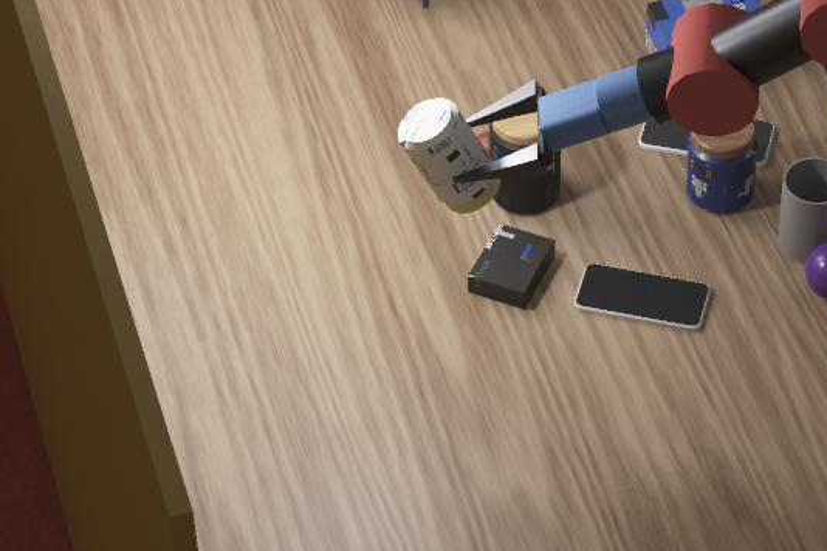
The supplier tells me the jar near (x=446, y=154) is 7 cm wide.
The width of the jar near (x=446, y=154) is 7 cm.
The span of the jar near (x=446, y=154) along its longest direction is 13 cm.
